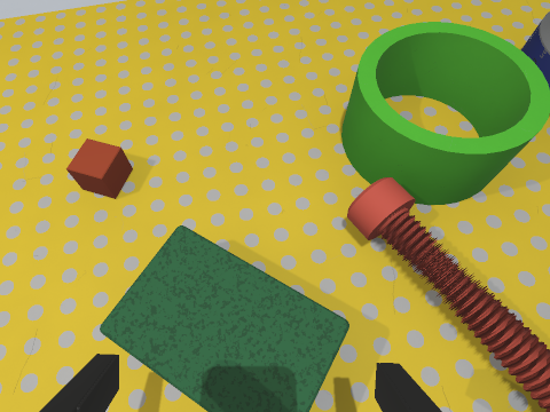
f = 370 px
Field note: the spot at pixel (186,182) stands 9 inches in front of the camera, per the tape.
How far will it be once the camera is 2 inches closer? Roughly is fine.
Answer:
7 inches
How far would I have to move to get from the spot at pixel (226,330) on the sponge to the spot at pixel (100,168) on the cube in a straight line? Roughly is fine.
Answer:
5 inches
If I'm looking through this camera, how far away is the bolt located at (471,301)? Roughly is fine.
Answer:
7 inches
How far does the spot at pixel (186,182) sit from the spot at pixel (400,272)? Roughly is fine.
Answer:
5 inches
